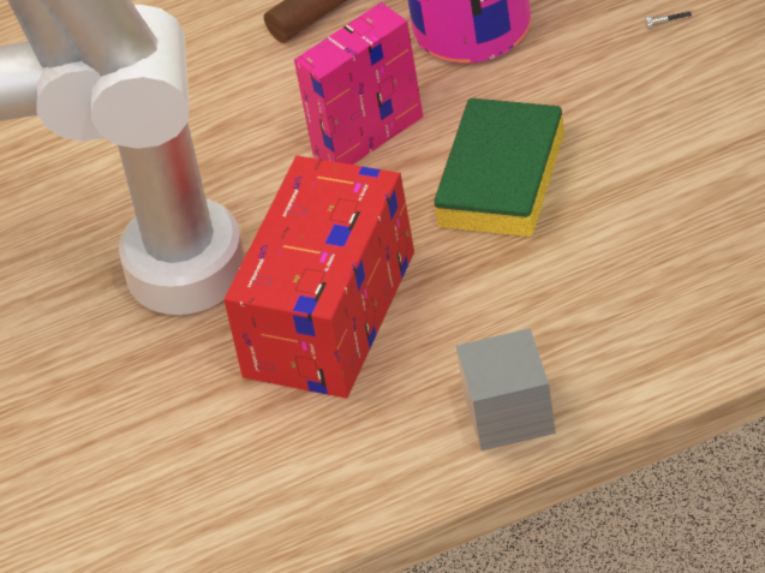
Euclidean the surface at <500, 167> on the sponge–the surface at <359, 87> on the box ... 0.1 metres.
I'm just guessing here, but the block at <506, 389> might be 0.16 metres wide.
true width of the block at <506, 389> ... 0.05 metres.
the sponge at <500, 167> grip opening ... 0.07 metres.
